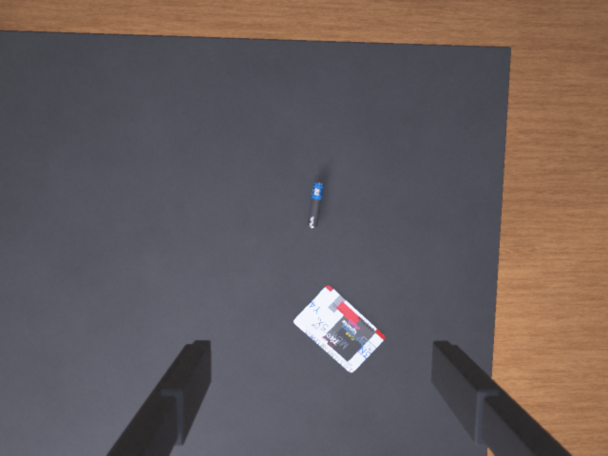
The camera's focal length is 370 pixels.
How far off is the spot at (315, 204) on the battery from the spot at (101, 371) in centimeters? 28 centimeters
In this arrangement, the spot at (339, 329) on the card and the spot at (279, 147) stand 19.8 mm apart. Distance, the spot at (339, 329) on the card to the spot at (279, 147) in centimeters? 19.8 mm can't be right. It looks like about 19.8 centimeters.
